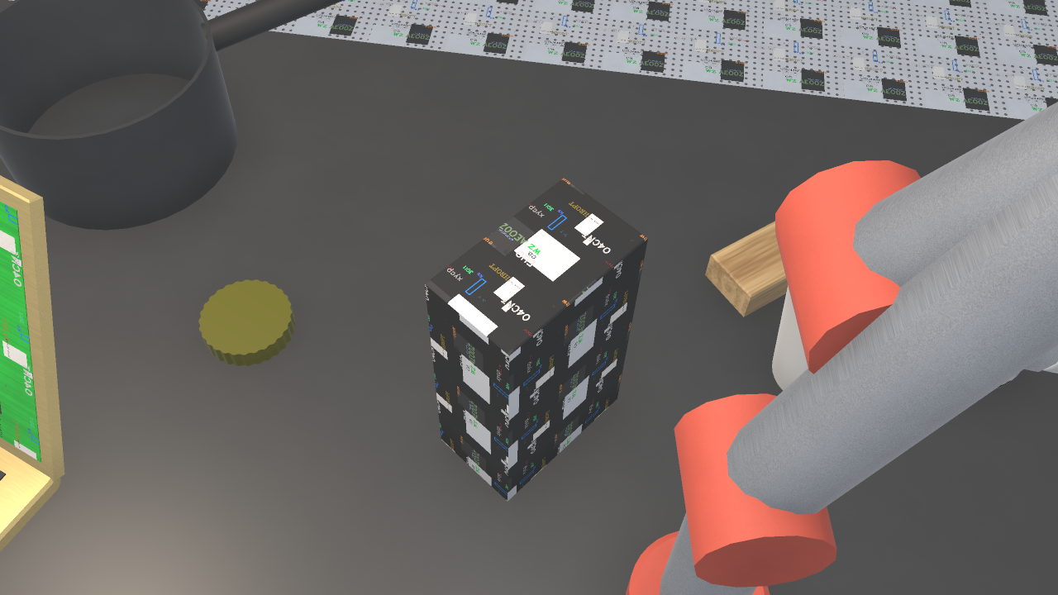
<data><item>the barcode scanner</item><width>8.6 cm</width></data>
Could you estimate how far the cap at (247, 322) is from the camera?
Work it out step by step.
Real span ≈ 6.0 cm
Edge pixels: (203, 340), (290, 305)
Span in the image = √((290 - 203)² + (340 - 305)²) = 94 px
Focal length ≈ 990 px
Depth = focal length · real span / span in the image = 990 · 6.0 / 94 = 63.2 cm
